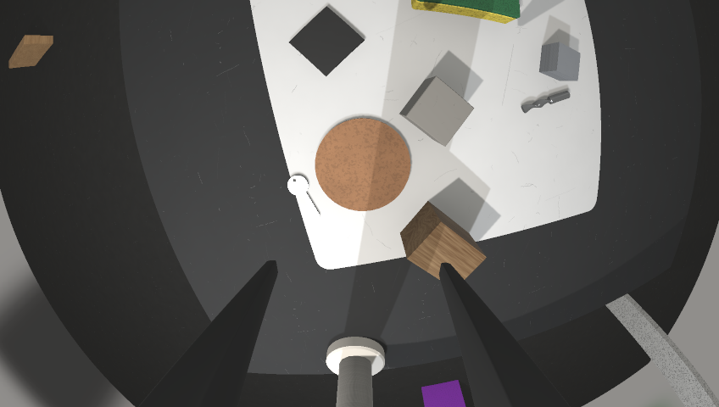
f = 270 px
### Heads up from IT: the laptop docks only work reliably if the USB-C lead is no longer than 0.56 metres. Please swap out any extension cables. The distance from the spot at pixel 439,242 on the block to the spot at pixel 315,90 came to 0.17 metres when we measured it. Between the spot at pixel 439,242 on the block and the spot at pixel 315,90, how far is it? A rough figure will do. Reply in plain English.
Straight-line distance, the spot at pixel 439,242 on the block to the spot at pixel 315,90: 0.17 metres.

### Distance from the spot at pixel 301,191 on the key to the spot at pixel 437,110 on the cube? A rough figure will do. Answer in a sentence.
Going straight from the spot at pixel 437,110 on the cube to the spot at pixel 301,191 on the key covers 0.14 metres.

